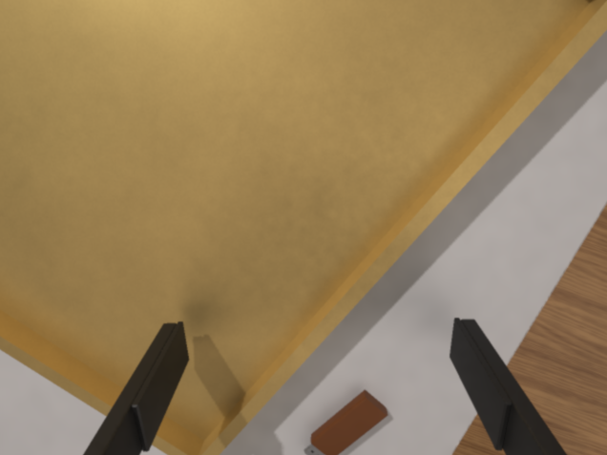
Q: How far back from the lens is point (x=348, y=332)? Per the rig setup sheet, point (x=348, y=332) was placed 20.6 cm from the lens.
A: 20.6 cm
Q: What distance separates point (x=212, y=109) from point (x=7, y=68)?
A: 9.5 cm
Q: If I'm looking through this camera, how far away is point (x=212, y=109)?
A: 17.5 cm
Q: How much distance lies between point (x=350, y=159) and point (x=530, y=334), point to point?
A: 145.9 cm
